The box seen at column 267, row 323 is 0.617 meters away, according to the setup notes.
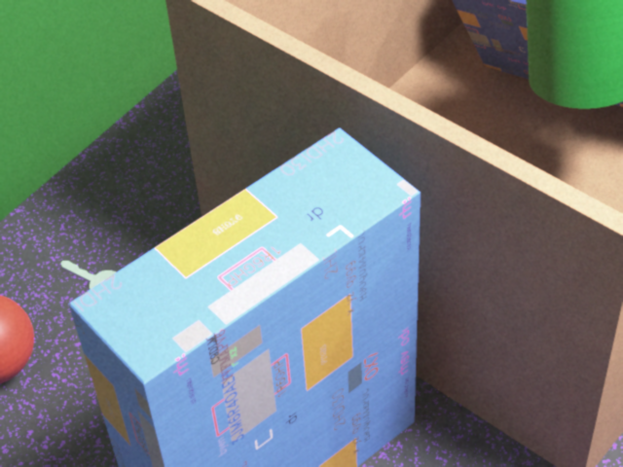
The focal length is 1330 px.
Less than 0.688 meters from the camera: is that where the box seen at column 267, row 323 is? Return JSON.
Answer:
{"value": true}
